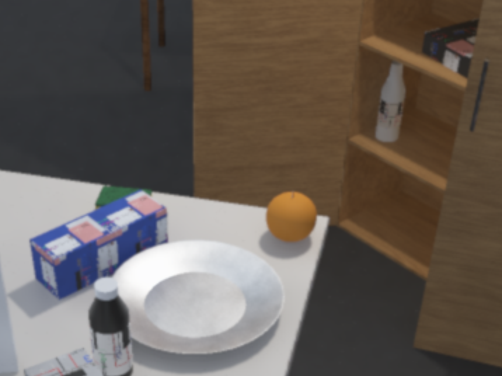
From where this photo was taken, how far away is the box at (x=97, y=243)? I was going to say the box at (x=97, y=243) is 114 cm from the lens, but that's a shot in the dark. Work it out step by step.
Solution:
Real size ≈ 22.4 cm
Edges: (35, 273), (166, 212)
Apparent size = √((166 − 35)² + (273 − 212)²) = 145 px
Focal length ≈ 910 px
Depth = focal length × real size / apparent size = 910 × 22.4 / 145 = 140.6 cm
